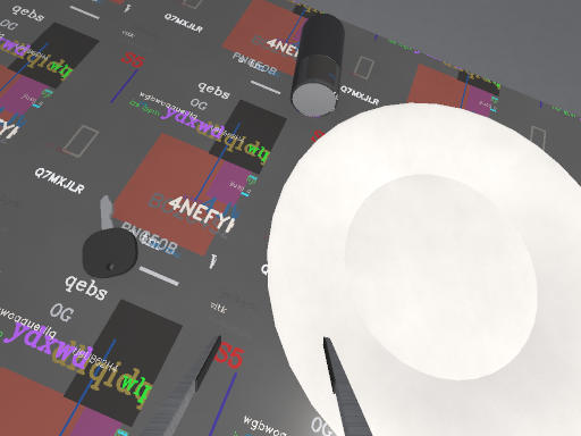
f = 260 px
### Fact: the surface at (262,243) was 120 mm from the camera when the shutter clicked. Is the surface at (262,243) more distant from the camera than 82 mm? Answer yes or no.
yes

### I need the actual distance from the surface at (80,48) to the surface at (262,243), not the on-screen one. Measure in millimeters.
It comes to 146 mm.

